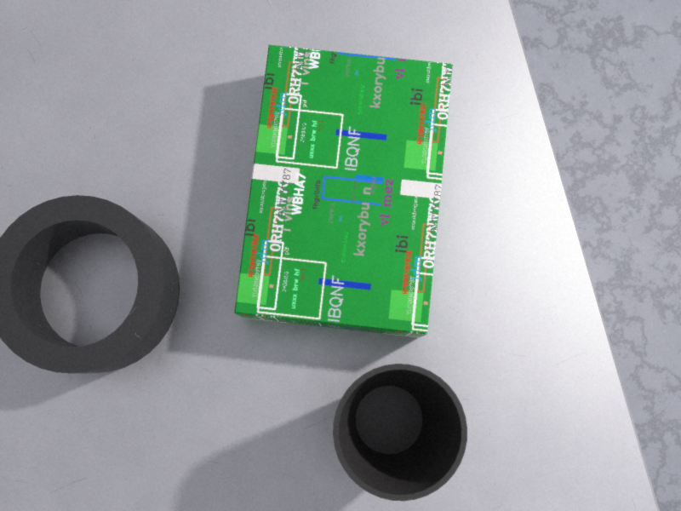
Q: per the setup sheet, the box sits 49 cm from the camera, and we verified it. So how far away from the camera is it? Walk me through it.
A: Depth ≈ 49.0 cm, as given
Answer: 49.0 cm
